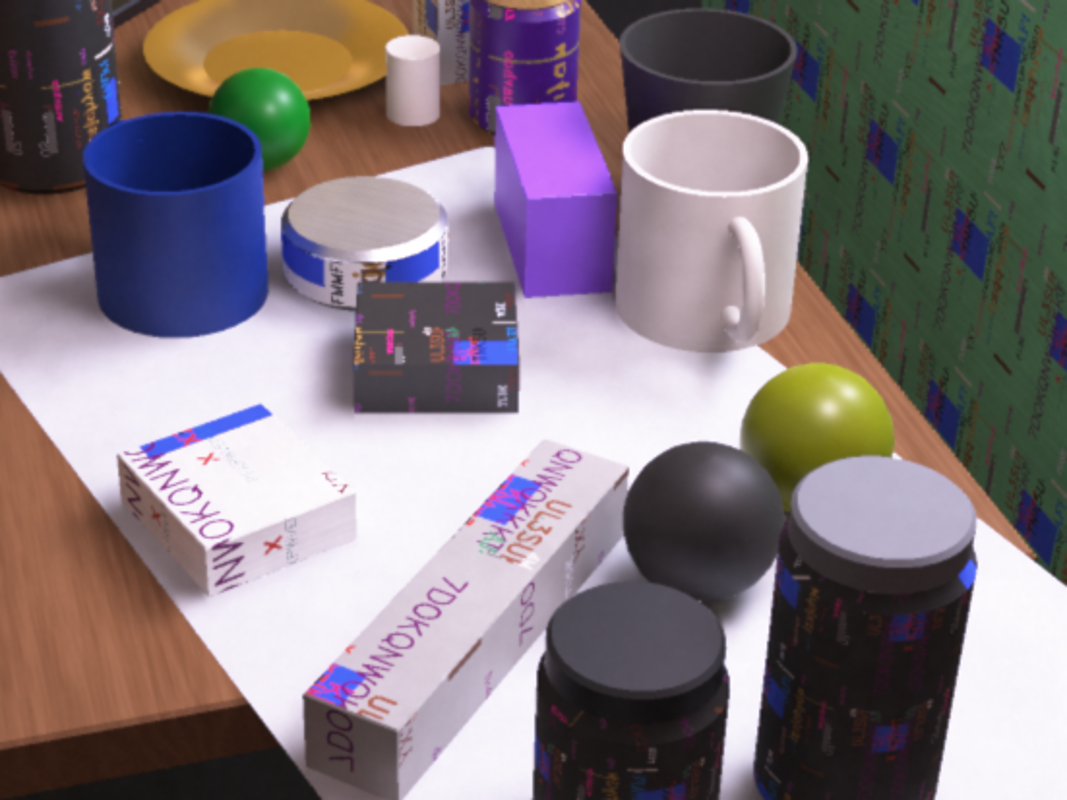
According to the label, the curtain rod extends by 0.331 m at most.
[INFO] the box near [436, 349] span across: 0.076 m
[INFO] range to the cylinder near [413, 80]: 1.254 m
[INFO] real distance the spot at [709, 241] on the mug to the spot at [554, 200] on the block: 0.088 m
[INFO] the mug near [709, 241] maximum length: 0.124 m
